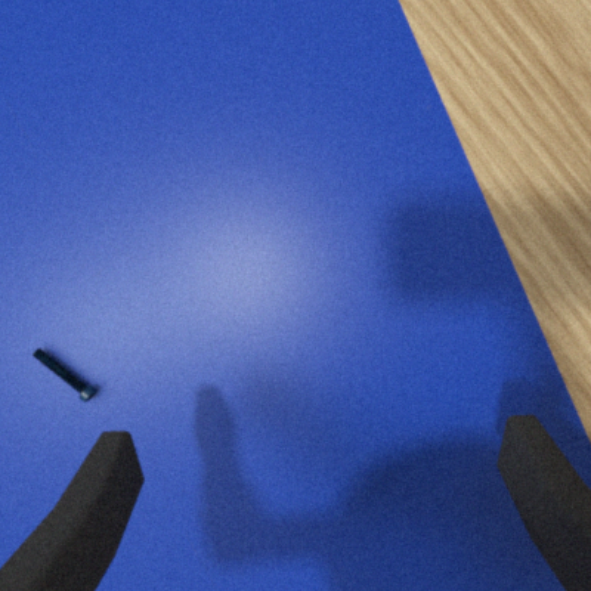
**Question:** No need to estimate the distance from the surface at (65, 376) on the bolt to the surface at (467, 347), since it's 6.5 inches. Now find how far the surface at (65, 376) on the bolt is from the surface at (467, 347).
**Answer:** 6.5 inches

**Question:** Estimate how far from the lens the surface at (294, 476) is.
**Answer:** 7.3 inches

